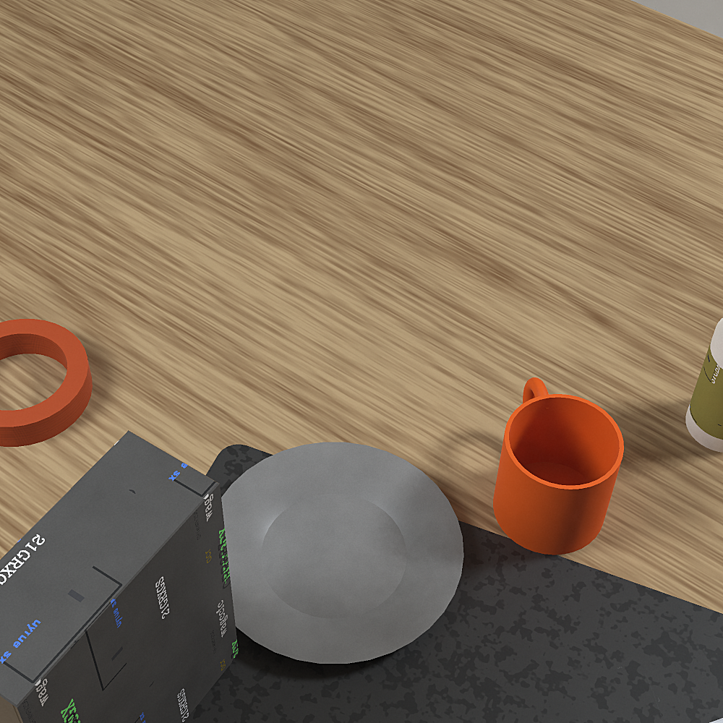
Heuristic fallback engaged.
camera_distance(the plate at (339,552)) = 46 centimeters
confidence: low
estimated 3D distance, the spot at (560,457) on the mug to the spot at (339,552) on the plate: 17.9 centimeters
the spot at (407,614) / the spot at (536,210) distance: 42.7 centimeters
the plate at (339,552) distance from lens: 89.8 centimeters
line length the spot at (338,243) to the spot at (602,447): 31.8 centimeters
